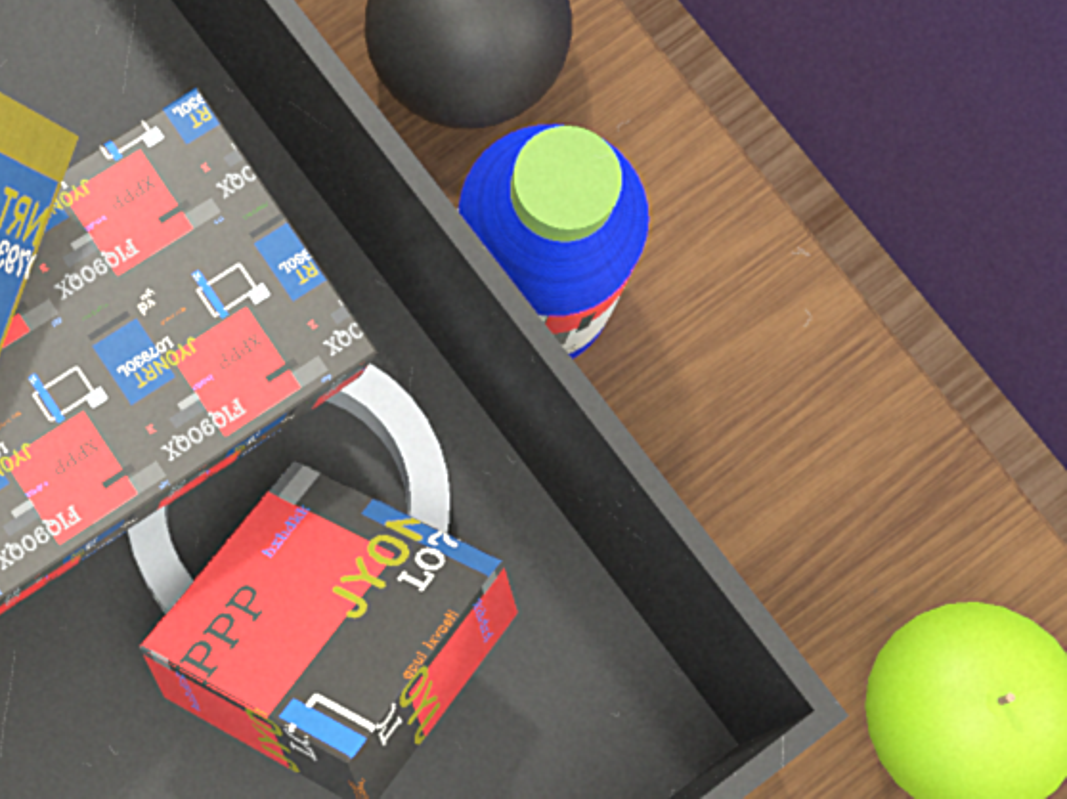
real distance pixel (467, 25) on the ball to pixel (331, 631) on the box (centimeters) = 19.1
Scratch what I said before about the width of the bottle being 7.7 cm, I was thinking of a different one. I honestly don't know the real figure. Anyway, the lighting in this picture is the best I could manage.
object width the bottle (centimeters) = 4.8
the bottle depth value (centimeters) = 70.3
